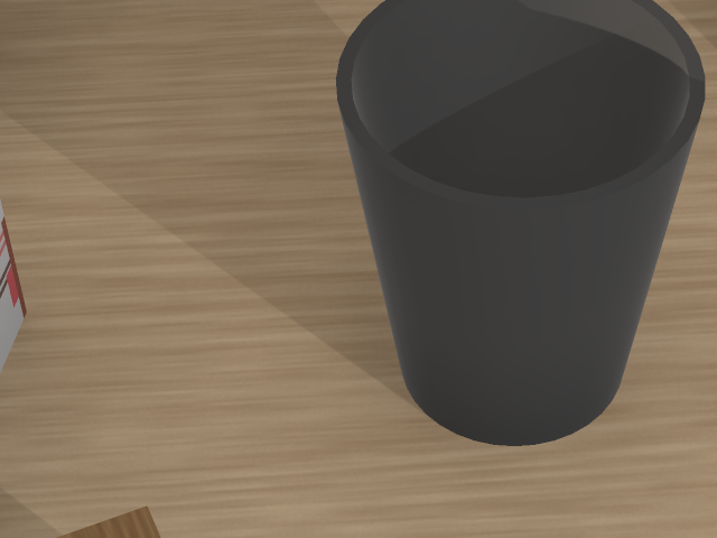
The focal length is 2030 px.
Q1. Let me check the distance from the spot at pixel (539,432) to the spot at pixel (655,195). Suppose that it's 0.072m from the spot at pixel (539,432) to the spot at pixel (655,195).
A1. 0.072m

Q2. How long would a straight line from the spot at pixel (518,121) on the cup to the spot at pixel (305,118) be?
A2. 0.086m

